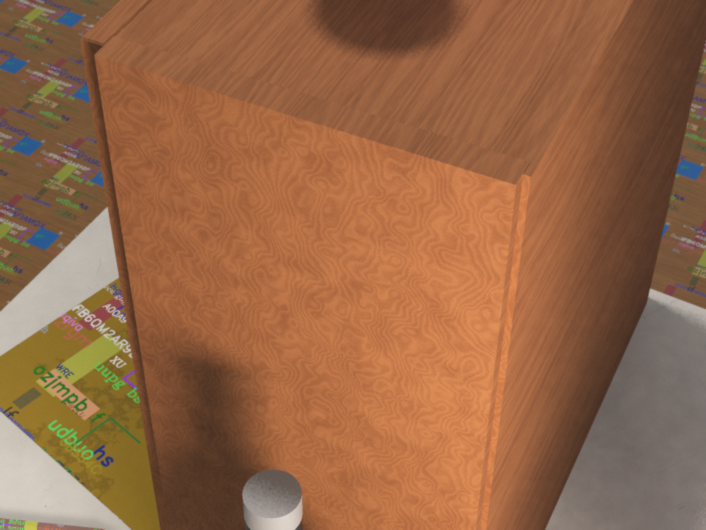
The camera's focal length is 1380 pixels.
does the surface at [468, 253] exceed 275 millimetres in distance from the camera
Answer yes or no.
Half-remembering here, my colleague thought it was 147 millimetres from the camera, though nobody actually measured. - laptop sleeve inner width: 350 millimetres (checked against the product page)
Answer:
Yes.
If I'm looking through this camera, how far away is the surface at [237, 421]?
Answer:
804 millimetres.
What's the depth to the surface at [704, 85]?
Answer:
2946 millimetres.
